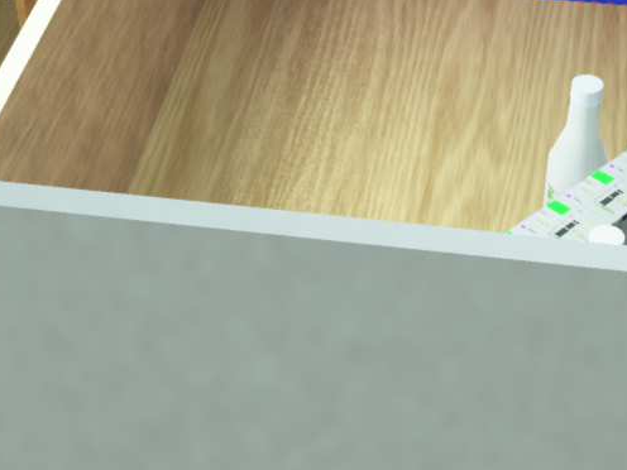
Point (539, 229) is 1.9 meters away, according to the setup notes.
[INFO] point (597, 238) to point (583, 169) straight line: 0.3 meters
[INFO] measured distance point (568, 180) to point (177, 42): 0.8 meters
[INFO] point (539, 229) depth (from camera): 1.9 meters
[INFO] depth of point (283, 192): 2.3 meters
